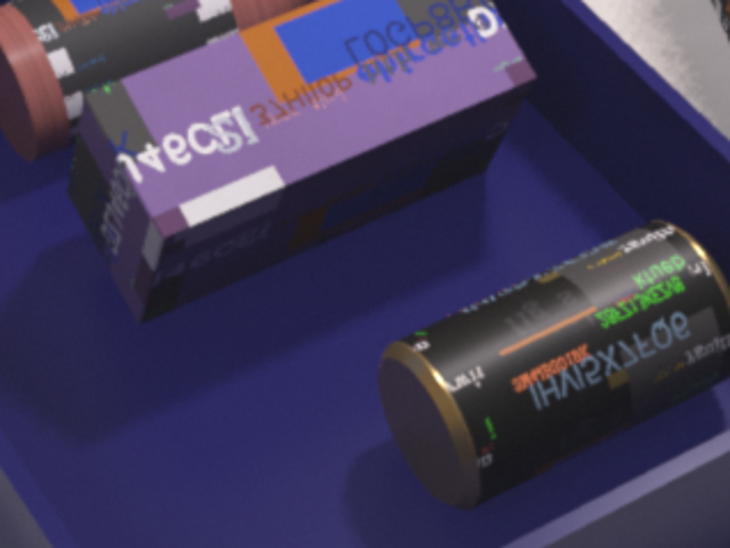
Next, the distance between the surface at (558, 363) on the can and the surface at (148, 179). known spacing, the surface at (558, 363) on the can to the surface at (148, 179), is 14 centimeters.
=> 14 centimeters
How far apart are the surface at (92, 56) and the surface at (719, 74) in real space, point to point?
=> 23 centimeters
